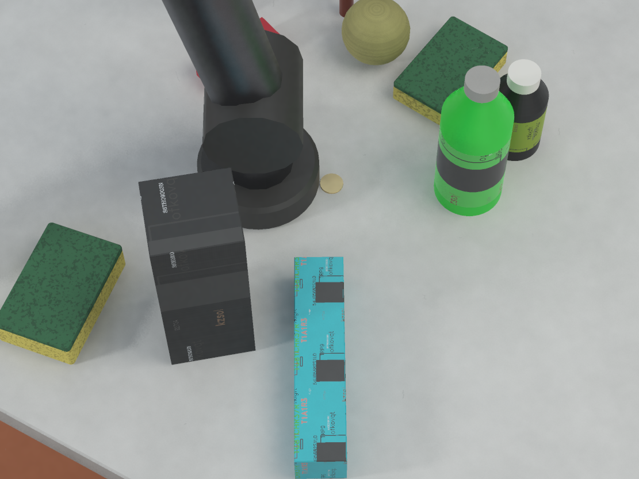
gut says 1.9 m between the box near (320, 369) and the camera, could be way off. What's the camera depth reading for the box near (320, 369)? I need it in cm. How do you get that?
Real size ≈ 4.3 cm
Edges: (294, 368), (345, 367)
Size in the image = √((345 - 294)² + (368 - 367)²) = 51 px
Focal length ≈ 1540 px
Depth = focal length × real size / size in the image = 1540 × 4.3 / 51 = 129.8 cm
